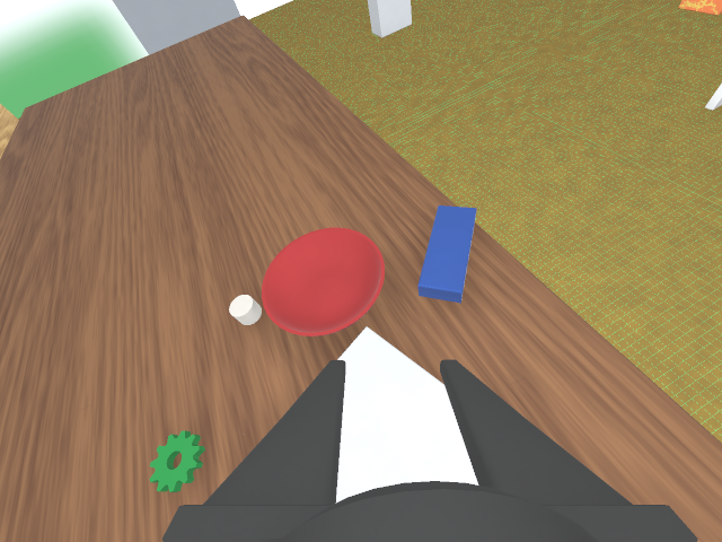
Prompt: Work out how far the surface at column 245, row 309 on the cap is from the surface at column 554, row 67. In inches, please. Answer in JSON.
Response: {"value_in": 86.9}

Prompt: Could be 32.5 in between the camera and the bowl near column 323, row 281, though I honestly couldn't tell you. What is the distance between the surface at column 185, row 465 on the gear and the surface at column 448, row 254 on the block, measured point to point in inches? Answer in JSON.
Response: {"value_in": 10.5}

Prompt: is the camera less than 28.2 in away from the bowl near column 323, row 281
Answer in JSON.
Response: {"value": true}

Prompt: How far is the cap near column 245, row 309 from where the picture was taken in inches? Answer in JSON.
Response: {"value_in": 11.4}

